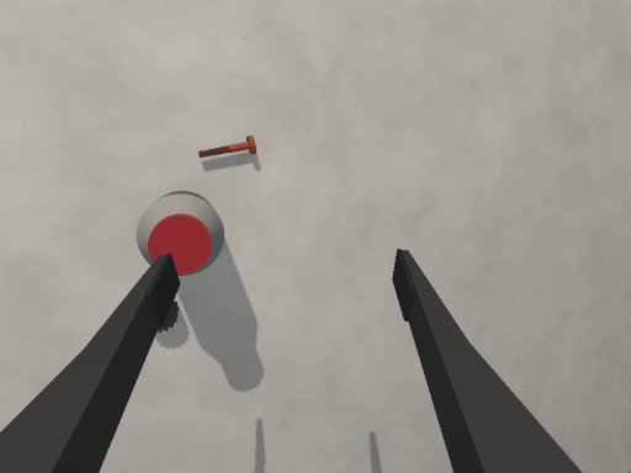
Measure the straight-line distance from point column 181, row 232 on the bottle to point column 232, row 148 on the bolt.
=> Straight line: 11.3 cm.
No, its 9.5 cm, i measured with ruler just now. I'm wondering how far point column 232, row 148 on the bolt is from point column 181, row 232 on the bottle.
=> It's 9.5 cm.
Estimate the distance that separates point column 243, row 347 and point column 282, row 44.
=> Straight line: 21.3 cm.
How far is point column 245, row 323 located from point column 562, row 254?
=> It comes to 31.8 cm.
